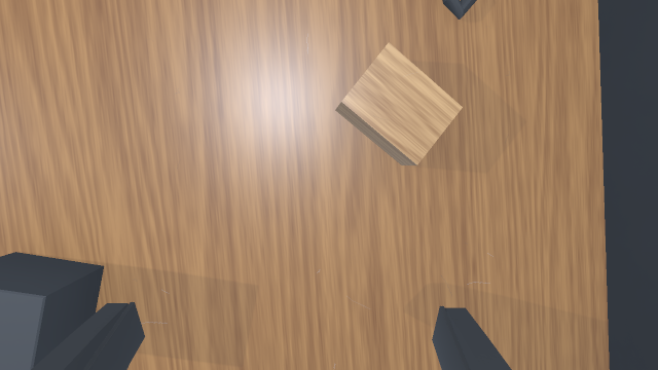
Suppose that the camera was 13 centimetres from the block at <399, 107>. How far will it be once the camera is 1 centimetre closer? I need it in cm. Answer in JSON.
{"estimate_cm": 12}
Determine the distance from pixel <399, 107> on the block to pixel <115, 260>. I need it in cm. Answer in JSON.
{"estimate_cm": 13.2}
